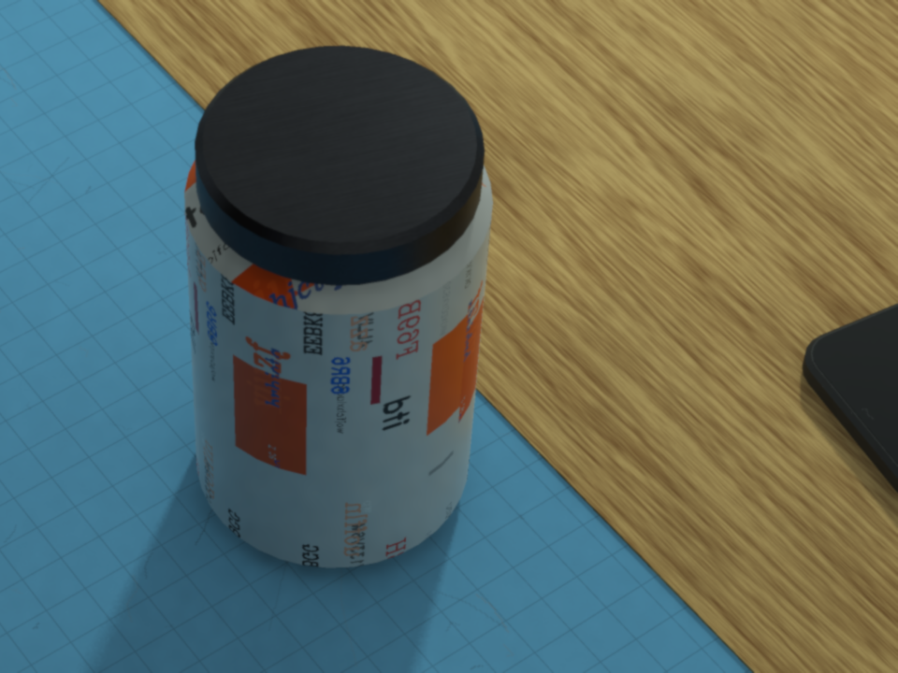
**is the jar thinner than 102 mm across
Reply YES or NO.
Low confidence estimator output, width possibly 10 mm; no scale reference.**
YES

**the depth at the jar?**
595 mm

